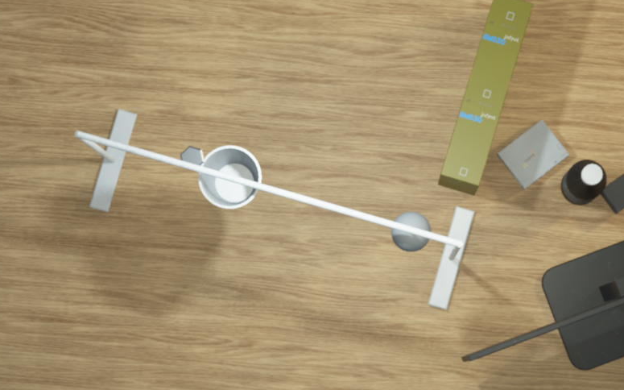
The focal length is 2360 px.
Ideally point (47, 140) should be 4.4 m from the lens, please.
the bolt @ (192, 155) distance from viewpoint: 3.3 m
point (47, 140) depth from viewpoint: 3.7 m
